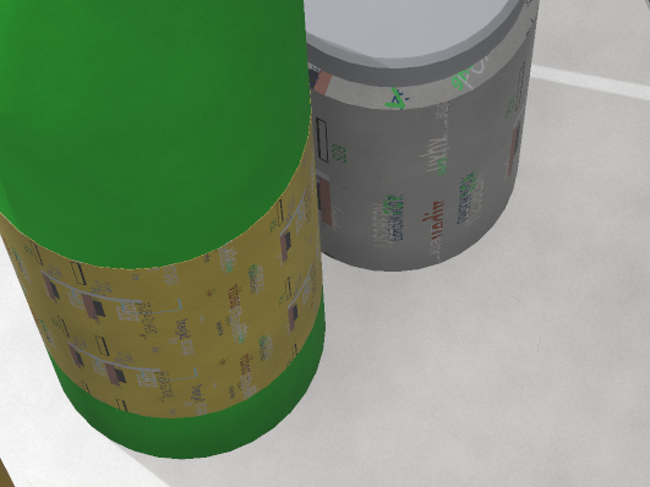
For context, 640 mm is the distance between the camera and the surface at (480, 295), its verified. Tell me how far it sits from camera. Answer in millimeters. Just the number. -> 640
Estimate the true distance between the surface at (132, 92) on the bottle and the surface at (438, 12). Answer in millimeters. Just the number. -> 126
